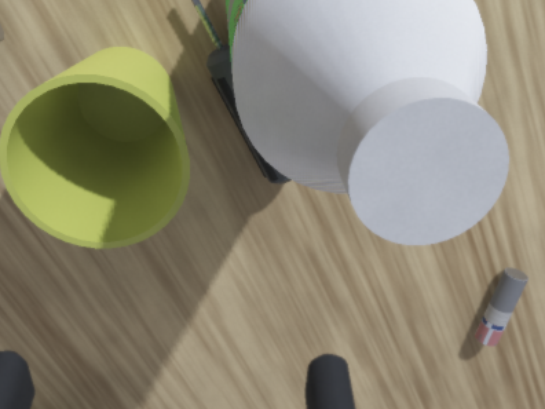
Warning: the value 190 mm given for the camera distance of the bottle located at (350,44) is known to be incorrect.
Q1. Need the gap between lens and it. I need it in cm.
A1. 14.2

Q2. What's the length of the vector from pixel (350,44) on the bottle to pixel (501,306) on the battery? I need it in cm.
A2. 28.9

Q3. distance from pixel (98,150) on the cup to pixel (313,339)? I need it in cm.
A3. 18.2

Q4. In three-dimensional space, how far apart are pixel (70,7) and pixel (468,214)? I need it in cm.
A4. 24.1

